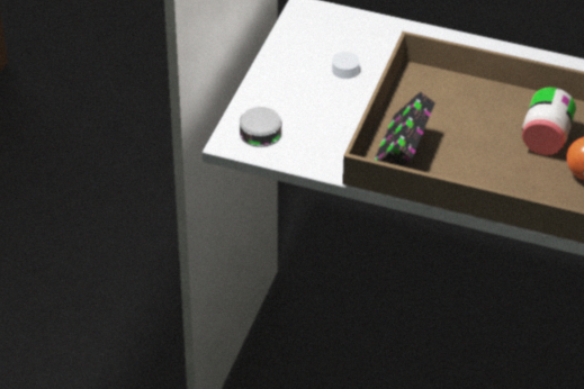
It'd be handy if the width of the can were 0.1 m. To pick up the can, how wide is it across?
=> The width of the can is 0.08 m.
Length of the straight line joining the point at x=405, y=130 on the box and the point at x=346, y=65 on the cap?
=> The straight-line distance between the point at x=405, y=130 on the box and the point at x=346, y=65 on the cap is 0.3 m.
